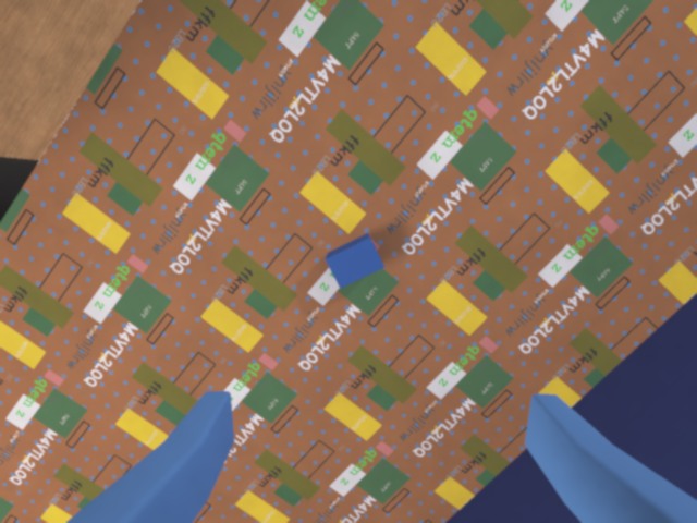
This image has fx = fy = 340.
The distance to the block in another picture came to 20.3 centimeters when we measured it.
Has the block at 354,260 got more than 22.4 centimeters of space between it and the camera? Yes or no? yes
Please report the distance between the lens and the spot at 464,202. 33.4 centimeters
